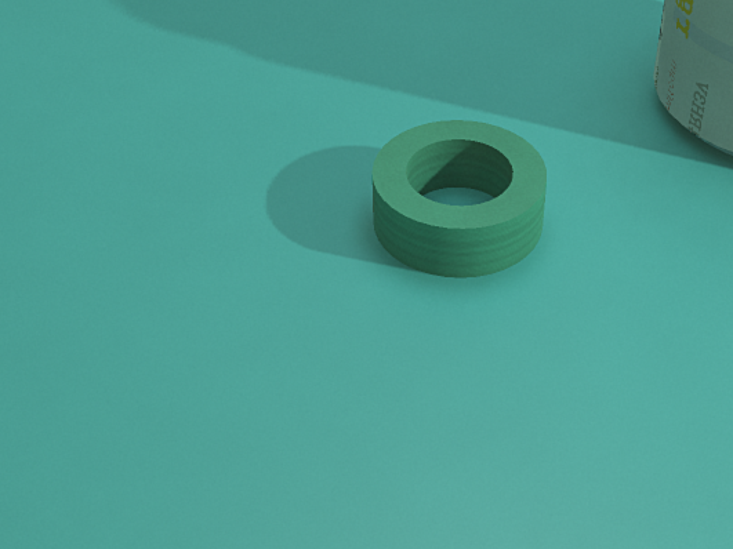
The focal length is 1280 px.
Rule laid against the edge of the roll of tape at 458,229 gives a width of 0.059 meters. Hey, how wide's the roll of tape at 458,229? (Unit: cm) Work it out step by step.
Actual span ≈ 5.9 cm (as stated)
There's nothing to calculate: the width is 5.9 cm.
